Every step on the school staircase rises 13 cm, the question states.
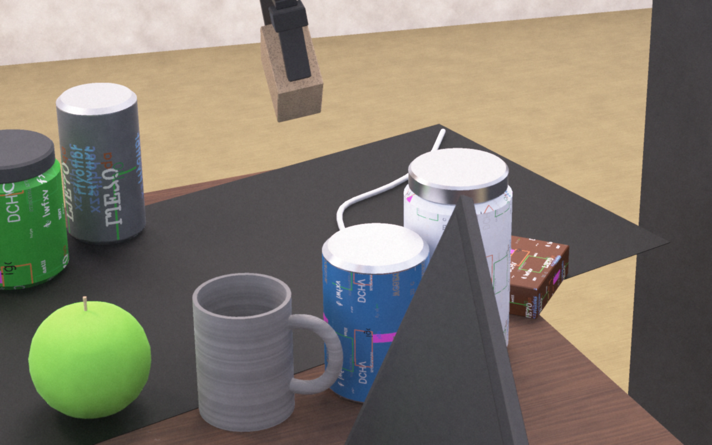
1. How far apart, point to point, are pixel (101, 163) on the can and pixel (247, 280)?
26.1 cm
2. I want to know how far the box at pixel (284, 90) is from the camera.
123.4 cm
